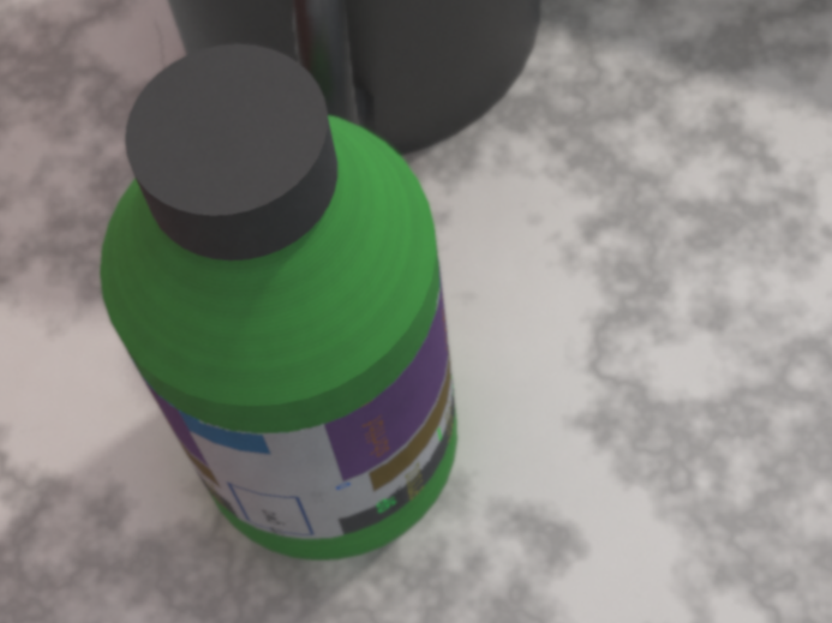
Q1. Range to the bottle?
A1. About 22 cm.

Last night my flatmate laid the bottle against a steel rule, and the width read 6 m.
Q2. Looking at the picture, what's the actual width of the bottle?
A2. 6 m can't be right. It looks like about 6 cm.

